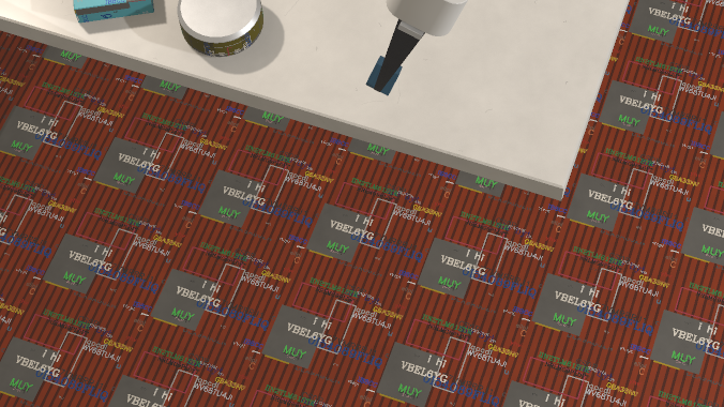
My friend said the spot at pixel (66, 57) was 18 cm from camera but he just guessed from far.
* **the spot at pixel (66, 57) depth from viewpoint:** 225.9 cm
